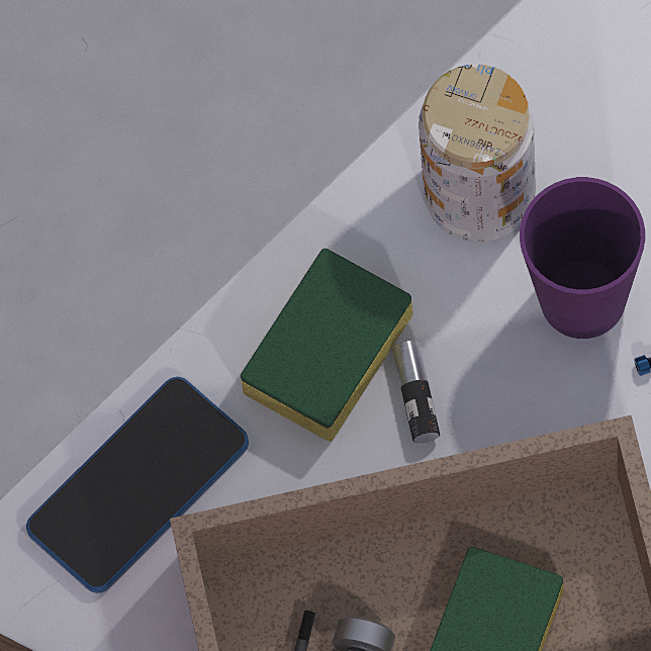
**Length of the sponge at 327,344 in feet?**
Looks like 0.4 feet.

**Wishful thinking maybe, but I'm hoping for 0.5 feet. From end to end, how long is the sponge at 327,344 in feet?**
About 0.4 feet, I think.

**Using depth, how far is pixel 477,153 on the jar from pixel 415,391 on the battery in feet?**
Roughly 0.6 feet in a straight line.

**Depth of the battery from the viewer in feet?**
About 12.5 feet from the camera.

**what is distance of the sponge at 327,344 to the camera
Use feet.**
It's about 12.4 feet away.

